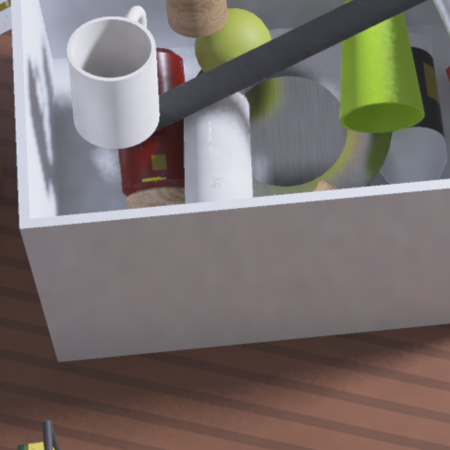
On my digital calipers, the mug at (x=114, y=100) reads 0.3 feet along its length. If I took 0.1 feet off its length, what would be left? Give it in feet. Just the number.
0.2
